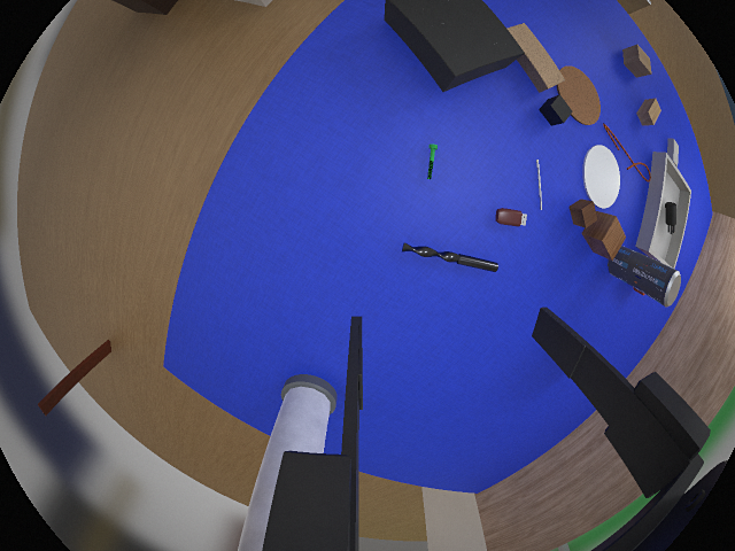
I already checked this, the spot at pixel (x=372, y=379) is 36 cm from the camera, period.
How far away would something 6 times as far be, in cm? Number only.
216
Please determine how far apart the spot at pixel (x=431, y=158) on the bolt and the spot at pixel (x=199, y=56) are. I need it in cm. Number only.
124.1
